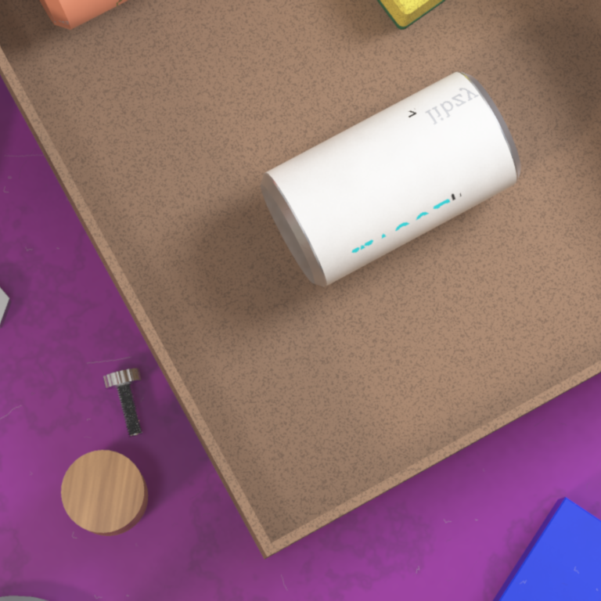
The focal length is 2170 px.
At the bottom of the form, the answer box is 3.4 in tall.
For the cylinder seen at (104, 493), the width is 1.7 in.
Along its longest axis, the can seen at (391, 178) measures 5 in.
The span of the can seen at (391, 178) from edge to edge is 2.6 in.
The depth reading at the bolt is 44.2 in.
